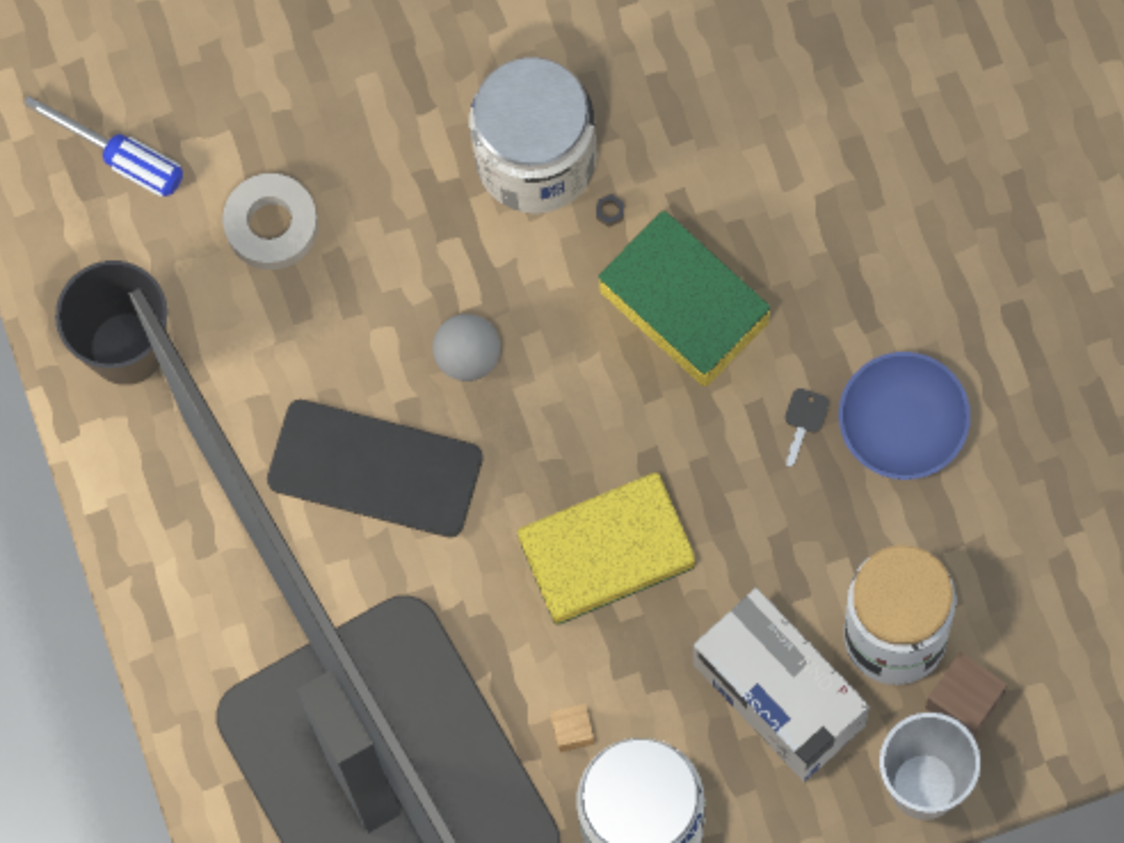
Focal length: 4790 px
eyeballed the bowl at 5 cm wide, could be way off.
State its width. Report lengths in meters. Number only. 0.09
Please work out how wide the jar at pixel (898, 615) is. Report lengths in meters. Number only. 0.07
